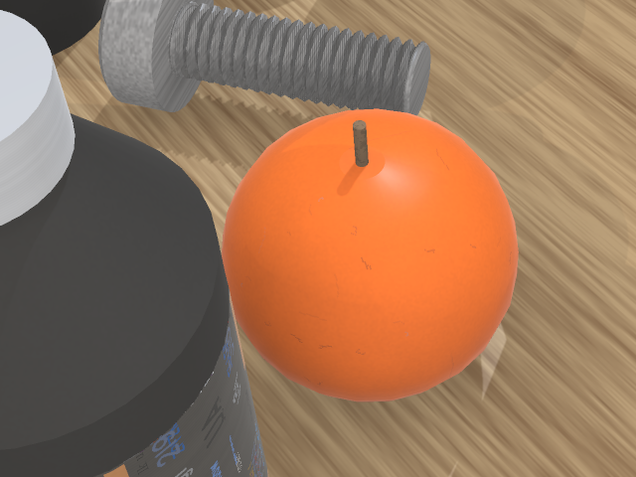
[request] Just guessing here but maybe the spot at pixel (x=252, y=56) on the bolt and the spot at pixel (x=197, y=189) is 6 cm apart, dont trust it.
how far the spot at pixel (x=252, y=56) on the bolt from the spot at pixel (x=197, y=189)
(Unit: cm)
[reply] around 12 cm
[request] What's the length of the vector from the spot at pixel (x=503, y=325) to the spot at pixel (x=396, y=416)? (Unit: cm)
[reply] around 3 cm
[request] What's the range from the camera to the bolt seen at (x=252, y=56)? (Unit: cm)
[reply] around 32 cm
